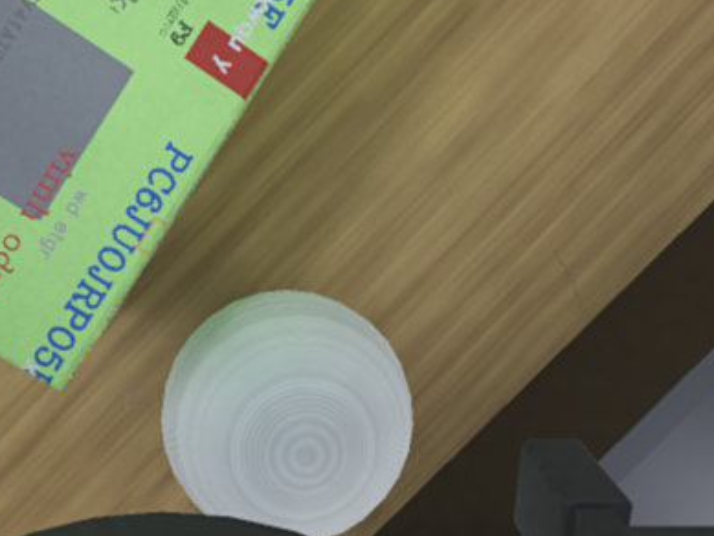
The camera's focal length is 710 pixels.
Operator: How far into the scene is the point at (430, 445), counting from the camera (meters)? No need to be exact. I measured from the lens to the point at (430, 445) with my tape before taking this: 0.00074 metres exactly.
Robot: About 0.2 metres, going by the photo. Is 0.00074 metres a typo?
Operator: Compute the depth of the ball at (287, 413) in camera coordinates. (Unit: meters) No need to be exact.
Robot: ~0.13 metres
